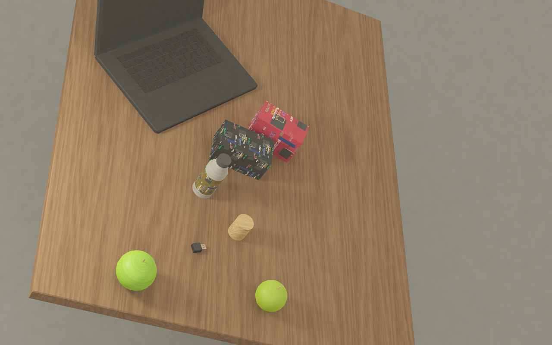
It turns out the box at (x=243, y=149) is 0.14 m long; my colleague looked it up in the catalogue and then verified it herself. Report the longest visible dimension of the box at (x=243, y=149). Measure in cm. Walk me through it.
Physical span = 14.0 cm (your figure)
Answer: 14.0 cm
